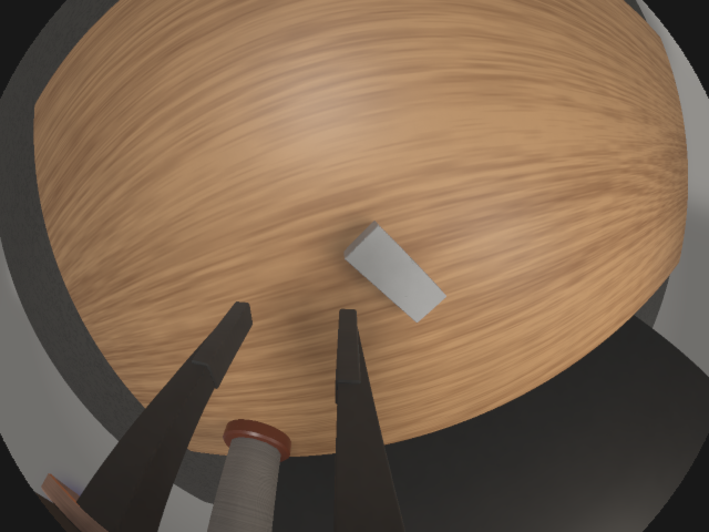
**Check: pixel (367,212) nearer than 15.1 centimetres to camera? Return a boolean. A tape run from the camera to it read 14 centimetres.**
true

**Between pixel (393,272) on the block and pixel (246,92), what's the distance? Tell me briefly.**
I get 14 centimetres.

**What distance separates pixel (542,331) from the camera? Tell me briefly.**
18.9 centimetres.

